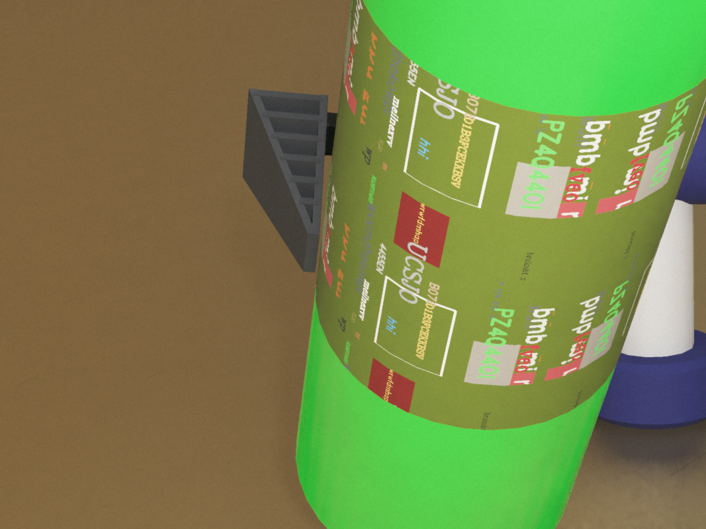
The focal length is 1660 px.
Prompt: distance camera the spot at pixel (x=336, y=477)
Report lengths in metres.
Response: 0.485 m

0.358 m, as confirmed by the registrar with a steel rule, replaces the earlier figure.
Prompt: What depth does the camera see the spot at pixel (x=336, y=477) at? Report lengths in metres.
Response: 0.358 m

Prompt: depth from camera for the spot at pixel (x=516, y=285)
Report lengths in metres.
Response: 0.293 m

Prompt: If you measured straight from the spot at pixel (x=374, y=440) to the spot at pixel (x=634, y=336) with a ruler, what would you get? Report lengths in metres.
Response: 0.31 m

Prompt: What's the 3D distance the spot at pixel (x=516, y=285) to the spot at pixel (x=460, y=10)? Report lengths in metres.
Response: 0.059 m

